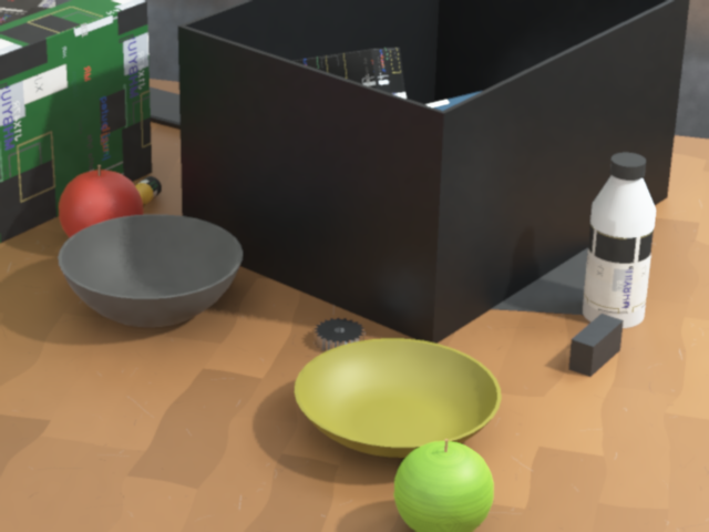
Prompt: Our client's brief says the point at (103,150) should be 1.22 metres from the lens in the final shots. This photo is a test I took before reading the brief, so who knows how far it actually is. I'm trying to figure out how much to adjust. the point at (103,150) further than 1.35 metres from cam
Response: yes

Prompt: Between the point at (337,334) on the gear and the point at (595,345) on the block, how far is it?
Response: 0.22 metres

